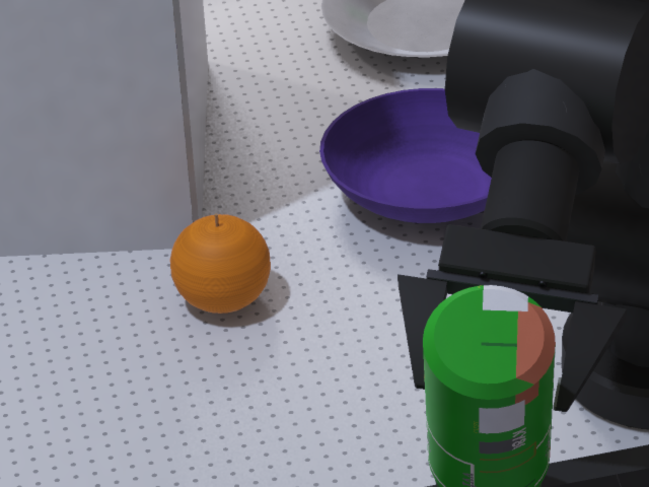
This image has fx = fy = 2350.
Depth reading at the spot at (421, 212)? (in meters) 1.74 meters.
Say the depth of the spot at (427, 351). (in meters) 1.23 meters.
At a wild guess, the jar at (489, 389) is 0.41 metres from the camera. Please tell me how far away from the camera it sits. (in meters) 1.22 meters.
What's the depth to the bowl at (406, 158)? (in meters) 1.85 meters.
